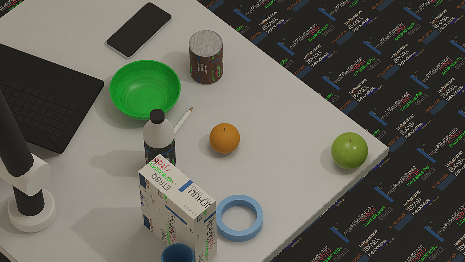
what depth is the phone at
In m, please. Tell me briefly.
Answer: Close to 3.49 m.
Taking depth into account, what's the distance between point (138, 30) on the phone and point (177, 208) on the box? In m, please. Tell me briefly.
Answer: 0.63 m
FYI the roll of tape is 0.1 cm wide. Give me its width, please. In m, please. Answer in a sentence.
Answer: That 0.1 cm doesn't fit this picture. I'd estimate 0.1 m.
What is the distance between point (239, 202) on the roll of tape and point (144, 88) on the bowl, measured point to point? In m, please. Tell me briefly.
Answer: roughly 0.37 m
